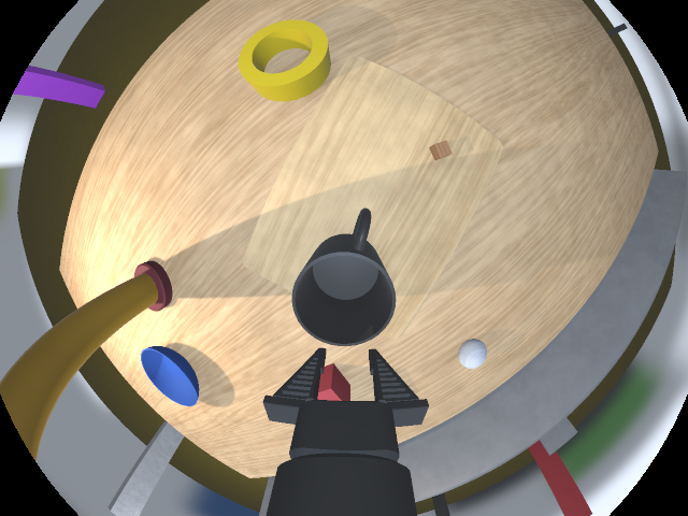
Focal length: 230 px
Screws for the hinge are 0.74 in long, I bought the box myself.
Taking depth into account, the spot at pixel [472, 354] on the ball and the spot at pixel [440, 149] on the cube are 11.3 in apart.
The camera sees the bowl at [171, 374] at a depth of 14.2 in.
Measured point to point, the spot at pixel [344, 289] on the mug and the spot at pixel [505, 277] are 10 in apart.
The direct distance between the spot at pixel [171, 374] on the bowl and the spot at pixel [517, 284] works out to 27.7 in.
